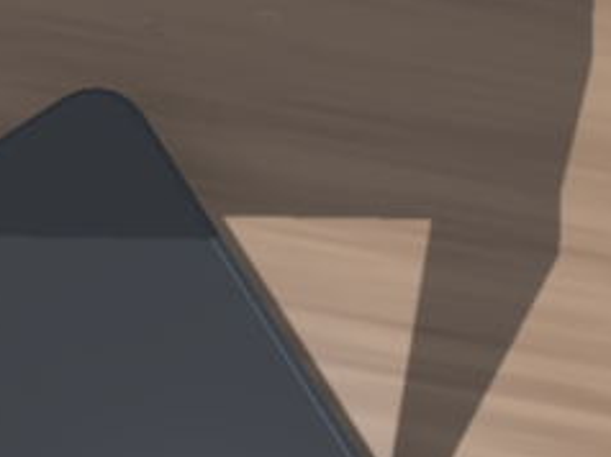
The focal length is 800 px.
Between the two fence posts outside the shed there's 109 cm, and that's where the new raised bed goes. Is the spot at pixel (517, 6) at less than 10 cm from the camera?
no
